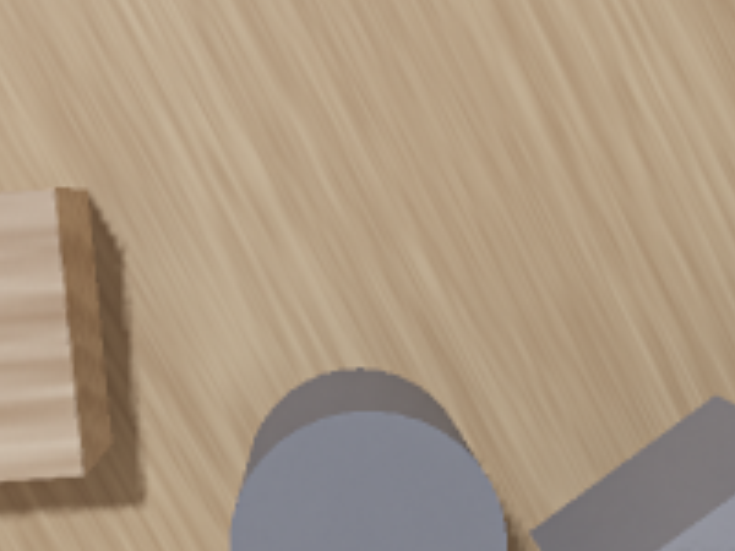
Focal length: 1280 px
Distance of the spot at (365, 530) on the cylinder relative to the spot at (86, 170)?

8.3 centimeters

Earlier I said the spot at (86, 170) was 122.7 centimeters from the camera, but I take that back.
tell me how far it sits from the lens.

21.7 centimeters

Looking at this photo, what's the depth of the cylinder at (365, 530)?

17.6 centimeters

